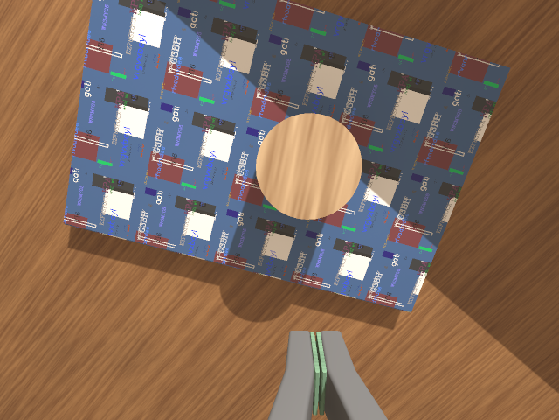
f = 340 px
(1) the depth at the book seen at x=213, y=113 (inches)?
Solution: 7.8 in
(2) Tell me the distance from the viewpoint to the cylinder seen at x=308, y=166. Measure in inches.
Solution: 6.3 in
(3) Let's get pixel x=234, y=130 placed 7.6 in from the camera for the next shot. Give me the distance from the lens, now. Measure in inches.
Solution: 7.9 in
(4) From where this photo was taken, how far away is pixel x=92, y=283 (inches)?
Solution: 9.4 in
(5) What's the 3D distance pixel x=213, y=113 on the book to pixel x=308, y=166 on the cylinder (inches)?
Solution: 2.9 in
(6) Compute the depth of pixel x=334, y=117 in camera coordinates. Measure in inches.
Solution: 7.8 in
